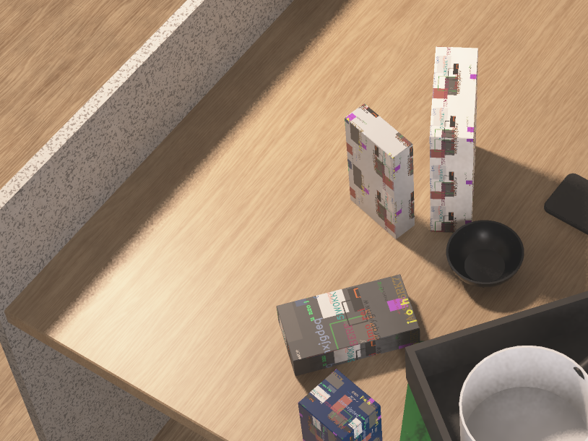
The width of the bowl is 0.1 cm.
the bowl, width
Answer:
That 0.1 cm doesn't fit this picture. I'd estimate 0.1 meters.
